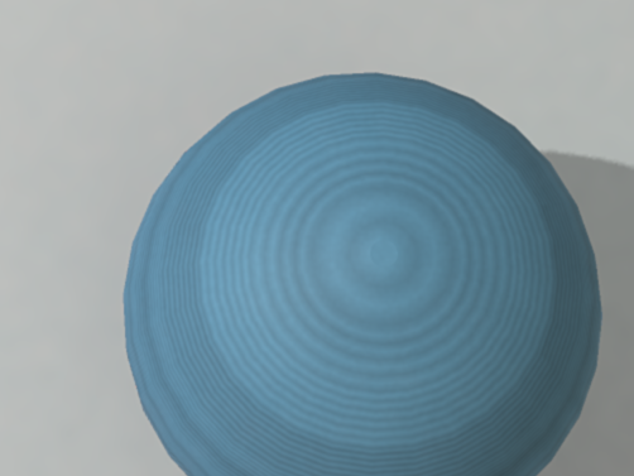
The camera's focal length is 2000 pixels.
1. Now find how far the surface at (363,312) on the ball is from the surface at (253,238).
15 mm.
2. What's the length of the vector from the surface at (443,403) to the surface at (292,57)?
78 mm.
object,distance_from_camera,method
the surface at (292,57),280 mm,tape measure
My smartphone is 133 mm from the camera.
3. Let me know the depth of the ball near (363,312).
213 mm.
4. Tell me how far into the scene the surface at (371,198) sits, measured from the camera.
216 mm.
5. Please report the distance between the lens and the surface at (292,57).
280 mm.
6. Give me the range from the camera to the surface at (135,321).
230 mm.
